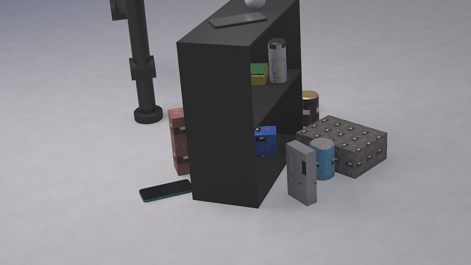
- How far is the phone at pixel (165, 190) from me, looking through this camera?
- 2.21m.
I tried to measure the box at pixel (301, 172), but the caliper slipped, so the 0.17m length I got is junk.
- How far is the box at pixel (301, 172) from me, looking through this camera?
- 2.06m.
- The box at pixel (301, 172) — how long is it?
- 0.18m.
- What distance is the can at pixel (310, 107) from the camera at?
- 2.52m.
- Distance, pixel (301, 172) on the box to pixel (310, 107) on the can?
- 0.51m.
